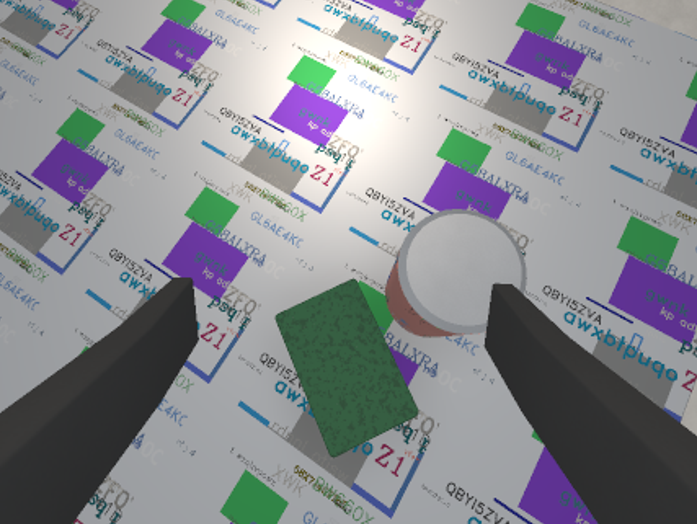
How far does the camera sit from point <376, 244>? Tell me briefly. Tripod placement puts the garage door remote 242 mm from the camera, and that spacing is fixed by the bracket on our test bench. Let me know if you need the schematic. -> About 338 mm.
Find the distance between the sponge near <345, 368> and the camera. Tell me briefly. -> 288 mm from the camera.
